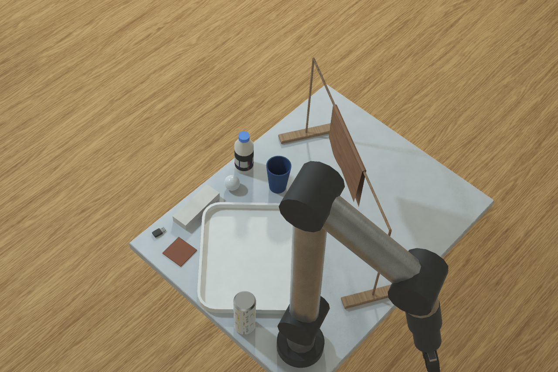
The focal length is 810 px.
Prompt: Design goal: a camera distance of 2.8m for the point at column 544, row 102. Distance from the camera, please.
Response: About 3.4m.

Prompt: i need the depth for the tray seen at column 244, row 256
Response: About 2.11m.

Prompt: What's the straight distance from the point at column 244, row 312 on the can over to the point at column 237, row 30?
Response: About 1.96m.

